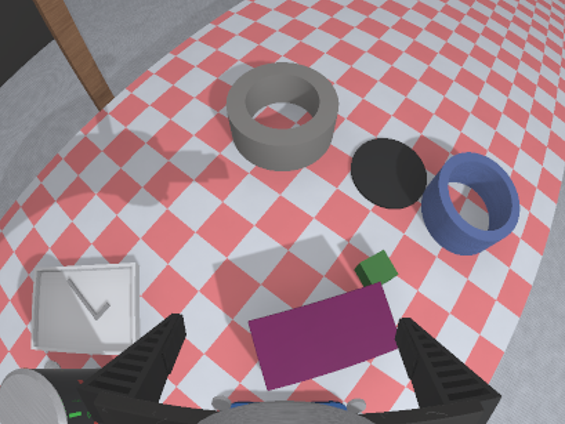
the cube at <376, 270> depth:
29 centimetres
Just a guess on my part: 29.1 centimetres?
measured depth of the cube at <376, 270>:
29 centimetres
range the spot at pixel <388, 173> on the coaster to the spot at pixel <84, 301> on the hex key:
34.2 centimetres
